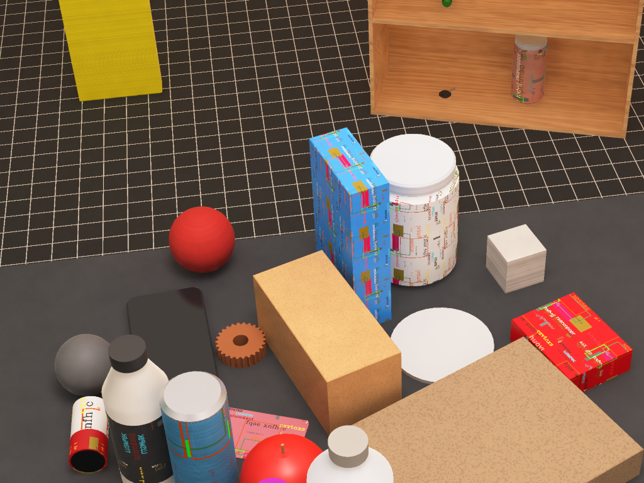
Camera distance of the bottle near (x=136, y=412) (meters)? Maybe 1.033 m.
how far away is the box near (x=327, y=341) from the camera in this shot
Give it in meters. I'd estimate 1.127 m.
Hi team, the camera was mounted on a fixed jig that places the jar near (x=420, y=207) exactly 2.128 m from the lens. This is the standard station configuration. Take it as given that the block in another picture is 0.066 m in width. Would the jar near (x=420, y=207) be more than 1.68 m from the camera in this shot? Yep
